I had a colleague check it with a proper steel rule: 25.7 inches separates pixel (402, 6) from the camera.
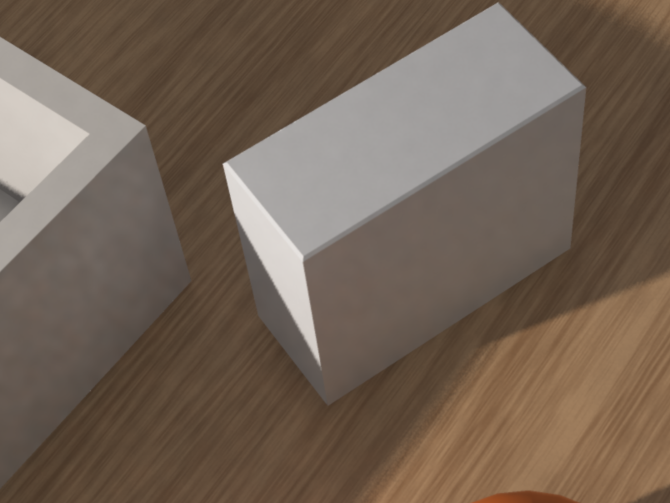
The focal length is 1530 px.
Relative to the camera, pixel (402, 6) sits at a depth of 25.7 inches.
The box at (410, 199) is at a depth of 19 inches.
